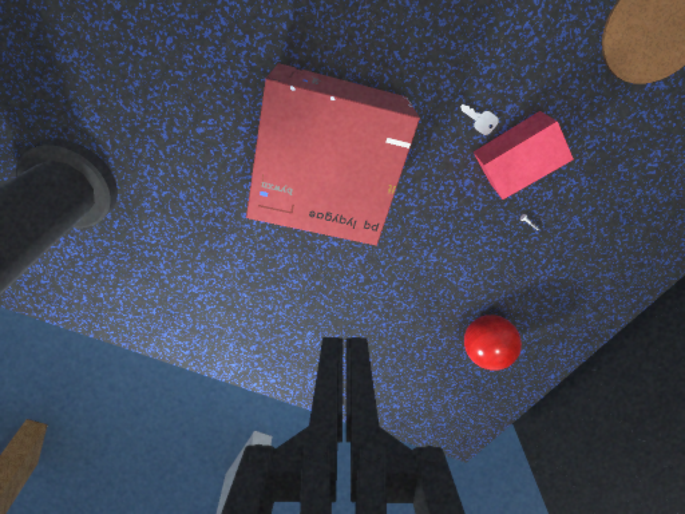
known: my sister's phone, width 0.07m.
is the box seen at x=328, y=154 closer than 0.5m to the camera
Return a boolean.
True

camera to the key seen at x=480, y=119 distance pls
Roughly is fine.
It's 0.41m away.

